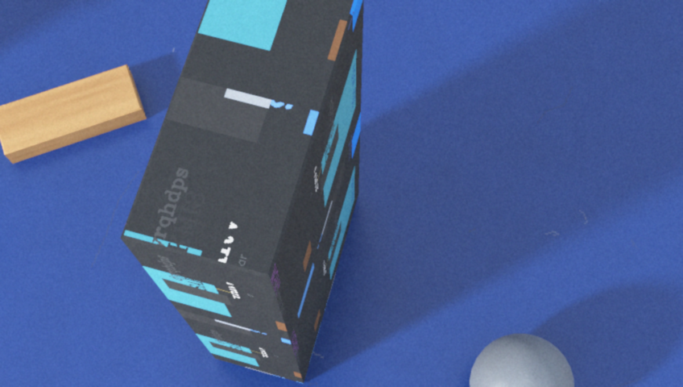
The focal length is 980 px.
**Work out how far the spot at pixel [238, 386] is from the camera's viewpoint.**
39.8 centimetres from the camera.

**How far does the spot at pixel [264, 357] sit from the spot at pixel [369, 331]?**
About 6.2 centimetres.

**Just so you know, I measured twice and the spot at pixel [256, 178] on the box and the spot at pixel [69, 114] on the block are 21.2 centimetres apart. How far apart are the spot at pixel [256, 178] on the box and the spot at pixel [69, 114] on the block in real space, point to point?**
Straight line: 21.2 centimetres.

